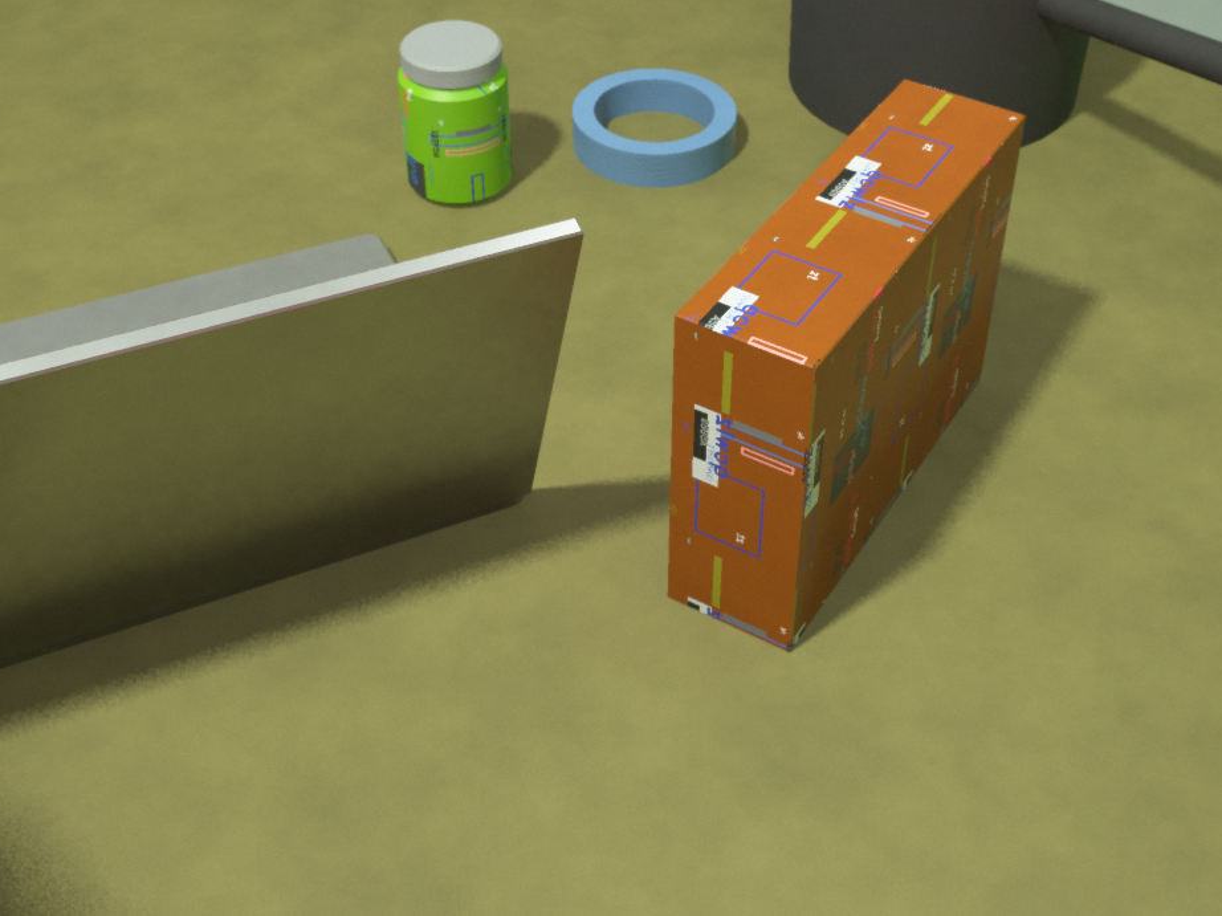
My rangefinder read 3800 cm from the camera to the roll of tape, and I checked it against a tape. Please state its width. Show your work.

3800 cm can't be right, so I'll go by the picture.
Depth ≈ 103.9 cm
Opposite edges: (573, 128), (734, 128)
Span in pixels = 734 − 573 = 161 px
Focal length ≈ 1690 px
Actual span = depth × span in pixels ÷ focal length = 103.9 × 161 ÷ 1690 = 9.9 cm
